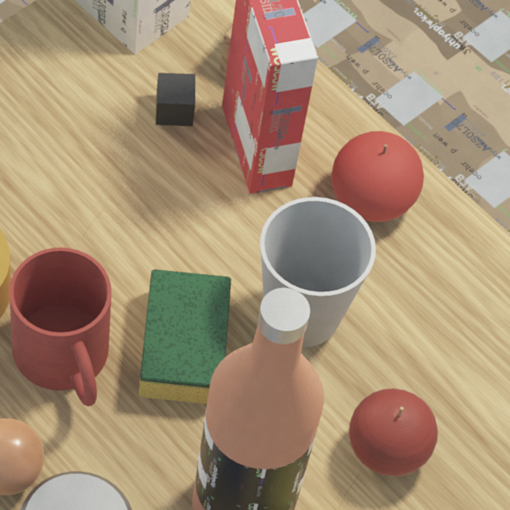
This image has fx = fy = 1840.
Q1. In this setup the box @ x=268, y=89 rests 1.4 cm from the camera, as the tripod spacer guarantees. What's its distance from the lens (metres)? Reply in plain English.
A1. It looks closer to 1.4 m, so I'd double-check that 1.4 cm.

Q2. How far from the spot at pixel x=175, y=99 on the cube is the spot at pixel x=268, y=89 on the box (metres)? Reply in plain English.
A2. They're about 0.15 m apart.

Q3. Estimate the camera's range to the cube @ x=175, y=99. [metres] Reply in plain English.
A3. The camera is 1.53 m from the cube @ x=175, y=99.

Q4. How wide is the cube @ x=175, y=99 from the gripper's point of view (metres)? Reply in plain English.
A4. 0.03 m or so.

